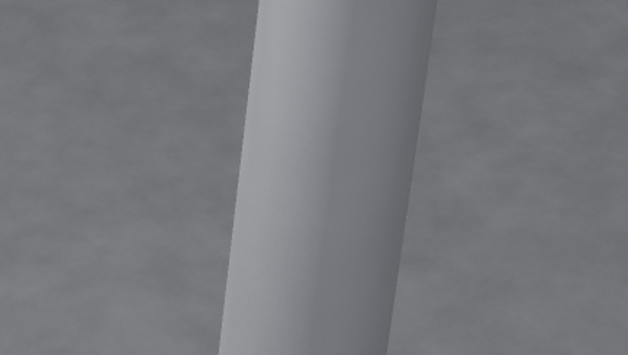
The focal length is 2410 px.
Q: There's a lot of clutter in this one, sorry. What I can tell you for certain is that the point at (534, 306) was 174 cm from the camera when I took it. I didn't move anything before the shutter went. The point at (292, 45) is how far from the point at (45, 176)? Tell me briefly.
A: I get 137 cm.
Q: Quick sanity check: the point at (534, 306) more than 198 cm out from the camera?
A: No.
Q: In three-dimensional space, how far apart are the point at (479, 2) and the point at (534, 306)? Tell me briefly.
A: I get 41 cm.
